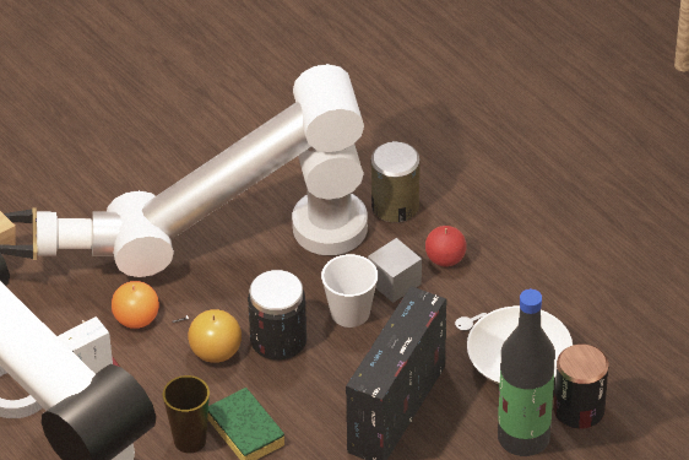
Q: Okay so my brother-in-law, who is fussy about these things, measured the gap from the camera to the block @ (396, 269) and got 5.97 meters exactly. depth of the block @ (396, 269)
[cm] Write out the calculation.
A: Depth = 597.0 cm, as given
Answer: 597.0 cm
